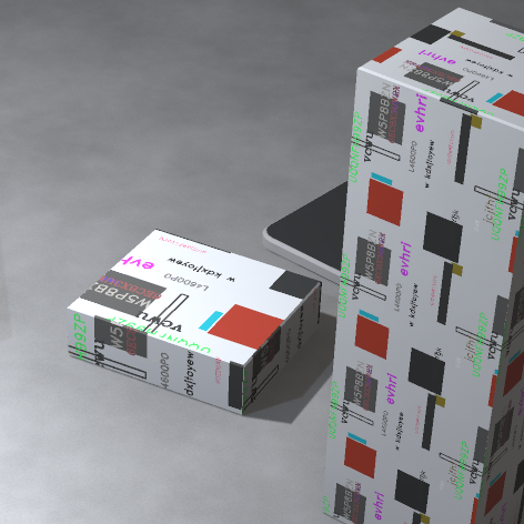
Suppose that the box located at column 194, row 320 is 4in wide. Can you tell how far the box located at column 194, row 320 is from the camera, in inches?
31in
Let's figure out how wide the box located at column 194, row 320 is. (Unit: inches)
4in
